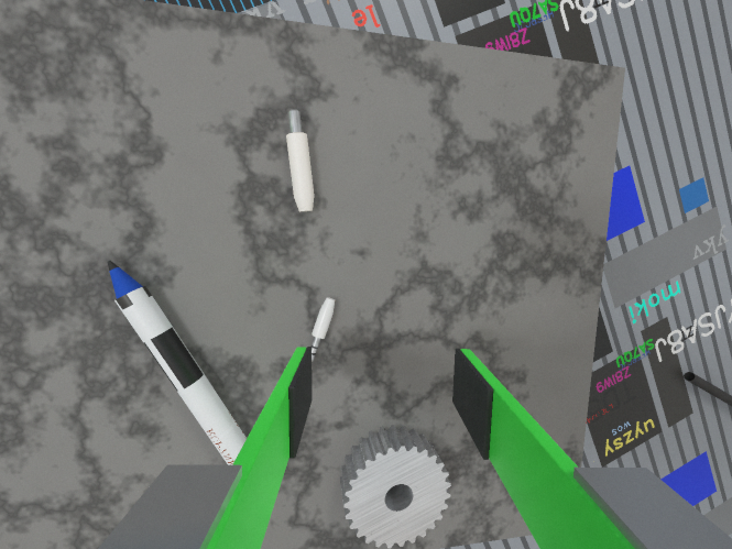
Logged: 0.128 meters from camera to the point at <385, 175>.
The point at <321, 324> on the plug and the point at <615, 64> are 0.162 meters apart.
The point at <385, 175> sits 0.128 meters from the camera.
